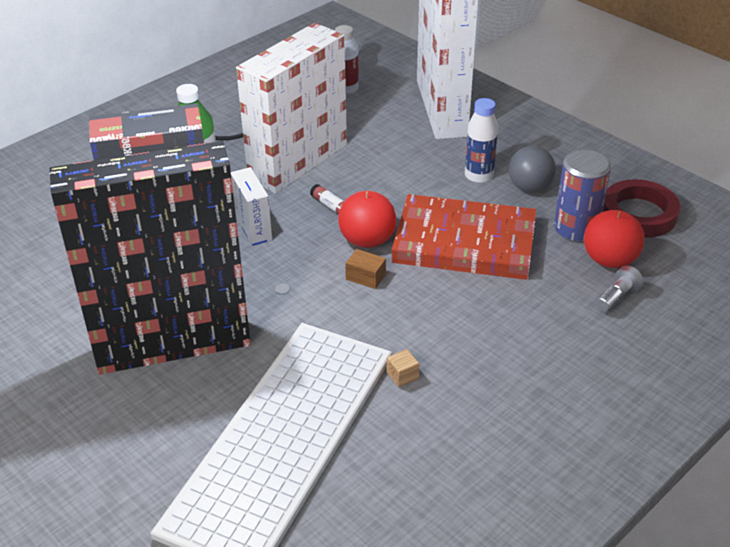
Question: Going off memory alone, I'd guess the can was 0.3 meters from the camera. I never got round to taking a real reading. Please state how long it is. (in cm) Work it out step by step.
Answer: Depth ≈ 146.1 cm
Edge pixels: (574, 241), (589, 150)
Size in the image = √((589 − 574)² + (241 − 150)²) = 92 px
Focal length ≈ 1020 px
Actual size = depth × size in the image ÷ focal length = 146.1 × 92 ÷ 1020 = 13.2 cm
